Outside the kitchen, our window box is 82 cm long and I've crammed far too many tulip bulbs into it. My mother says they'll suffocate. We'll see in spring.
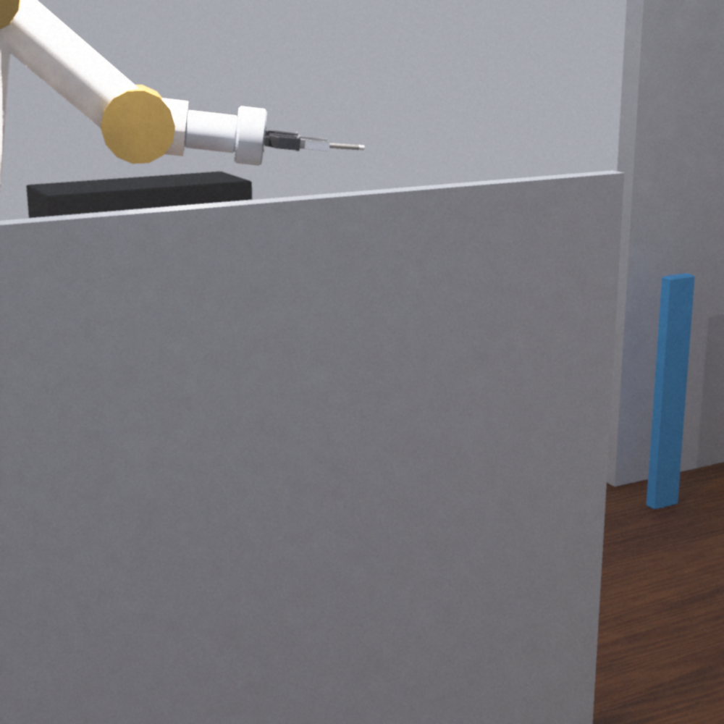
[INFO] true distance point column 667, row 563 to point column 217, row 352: 213 cm
